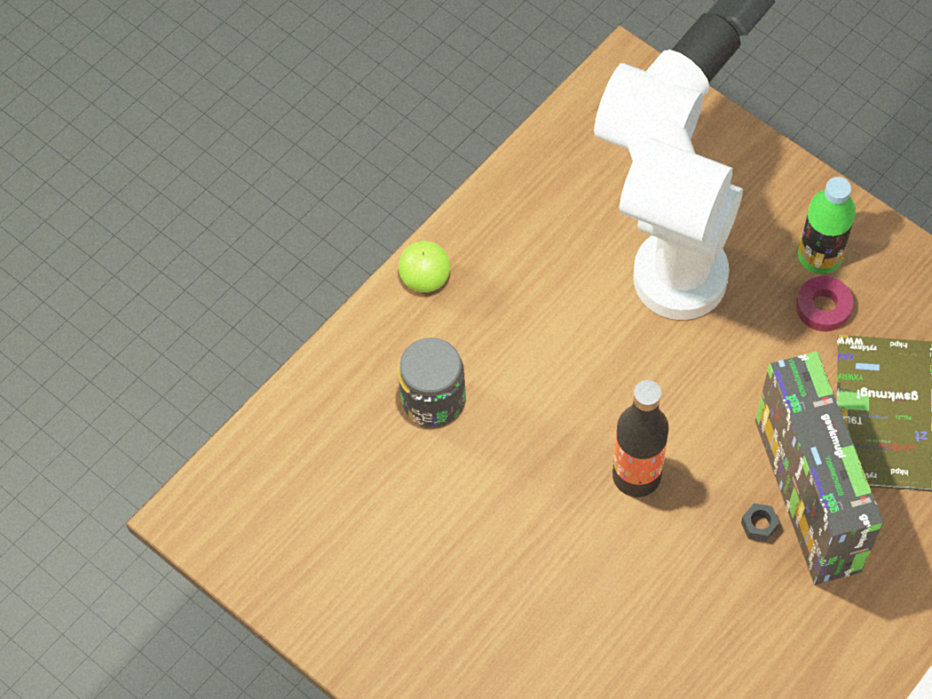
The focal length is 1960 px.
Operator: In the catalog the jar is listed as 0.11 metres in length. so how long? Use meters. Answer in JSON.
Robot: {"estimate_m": 0.11}
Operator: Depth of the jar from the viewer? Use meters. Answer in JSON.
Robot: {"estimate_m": 2.28}
